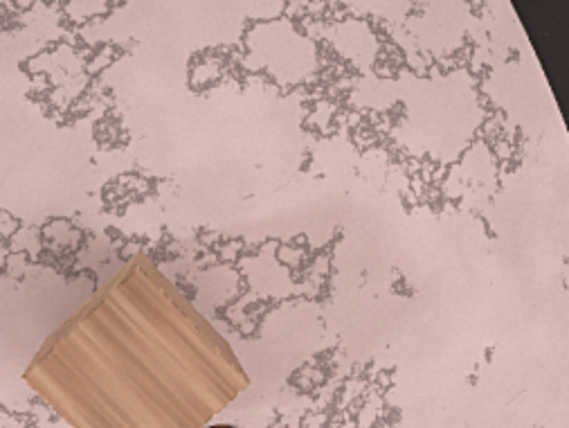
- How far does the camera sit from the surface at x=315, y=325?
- The camera sees the surface at x=315, y=325 at a depth of 25 centimeters.
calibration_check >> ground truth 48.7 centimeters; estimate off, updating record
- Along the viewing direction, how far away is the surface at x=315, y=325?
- The camera sees the surface at x=315, y=325 at a depth of 48.7 centimeters.
